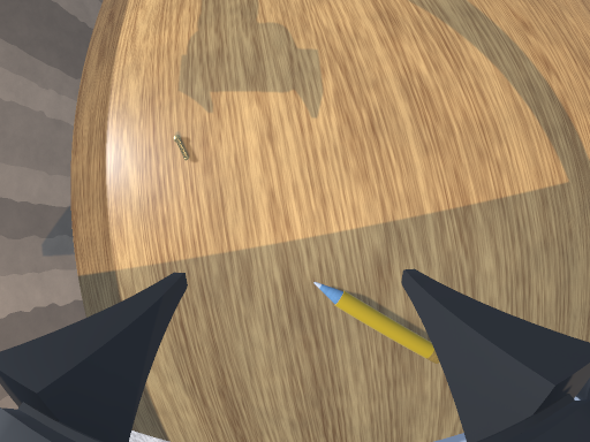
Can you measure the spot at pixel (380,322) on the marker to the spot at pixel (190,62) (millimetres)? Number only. 343
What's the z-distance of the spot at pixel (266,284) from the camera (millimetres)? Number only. 240
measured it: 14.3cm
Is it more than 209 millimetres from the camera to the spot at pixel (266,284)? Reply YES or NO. NO
